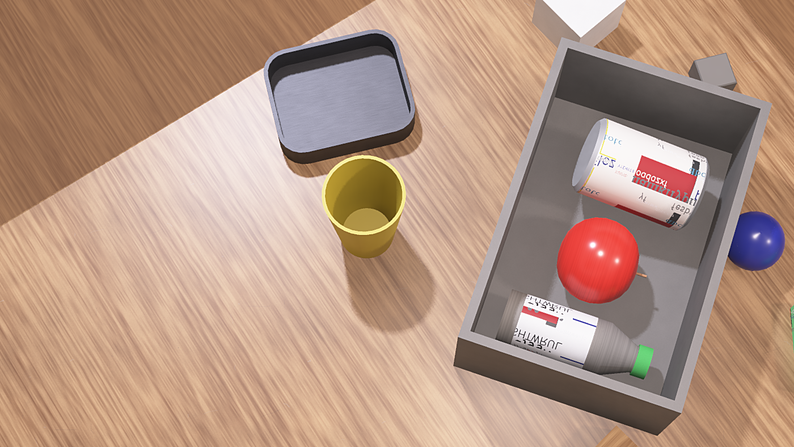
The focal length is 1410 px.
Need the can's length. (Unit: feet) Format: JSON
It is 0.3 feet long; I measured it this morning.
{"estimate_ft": 0.3}
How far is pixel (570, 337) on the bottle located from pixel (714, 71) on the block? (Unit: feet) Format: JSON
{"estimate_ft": 0.8}
